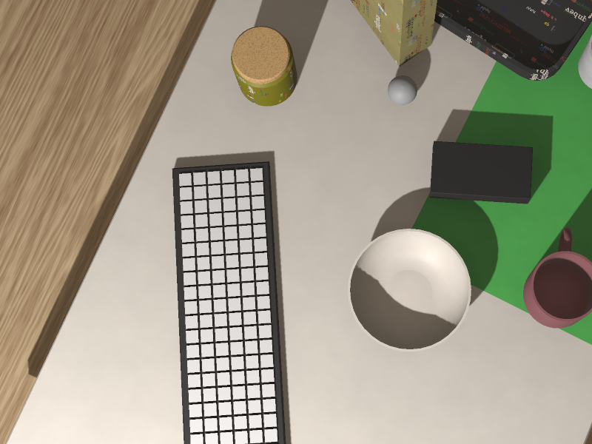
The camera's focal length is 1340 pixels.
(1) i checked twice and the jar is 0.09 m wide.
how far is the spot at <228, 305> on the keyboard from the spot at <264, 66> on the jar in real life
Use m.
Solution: 0.37
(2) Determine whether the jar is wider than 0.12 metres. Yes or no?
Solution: No.
